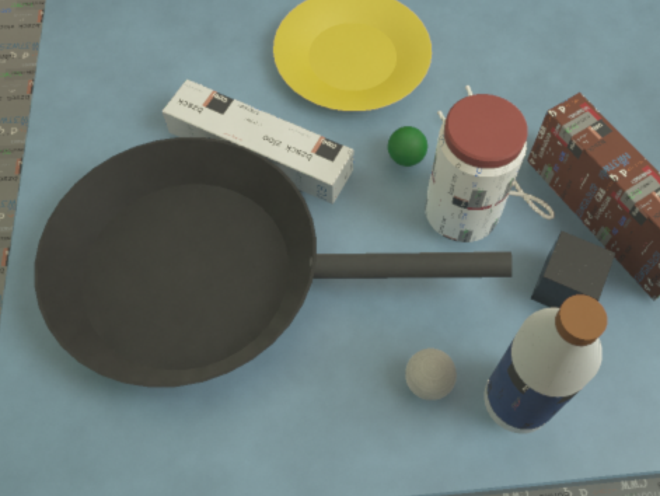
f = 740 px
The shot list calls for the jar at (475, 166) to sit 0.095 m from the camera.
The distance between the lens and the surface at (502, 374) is 0.557 m.
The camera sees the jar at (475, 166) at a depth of 0.579 m.
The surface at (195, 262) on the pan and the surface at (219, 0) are 0.331 m apart.
